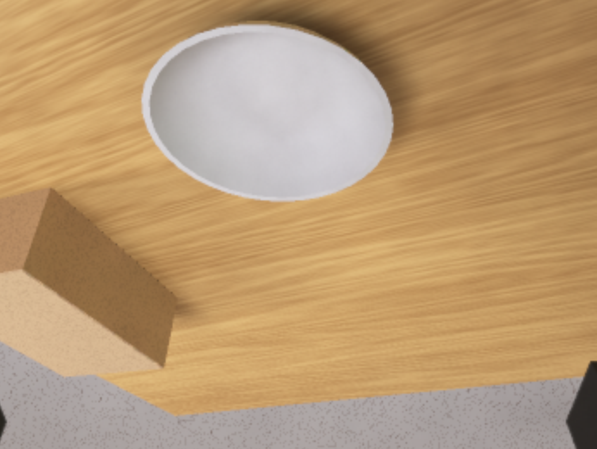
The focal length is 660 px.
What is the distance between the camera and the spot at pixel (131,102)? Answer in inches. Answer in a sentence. The spot at pixel (131,102) has a depth from the camera of 11.7 inches.
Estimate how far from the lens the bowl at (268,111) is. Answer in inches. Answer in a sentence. Relative to the camera, the bowl at (268,111) sits at a depth of 11.4 inches.
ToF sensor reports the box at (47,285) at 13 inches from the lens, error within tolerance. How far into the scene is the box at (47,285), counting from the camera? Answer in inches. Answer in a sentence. The camera sees the box at (47,285) at a depth of 13 inches.
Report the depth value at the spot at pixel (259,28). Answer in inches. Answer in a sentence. The spot at pixel (259,28) is at a depth of 8.7 inches.
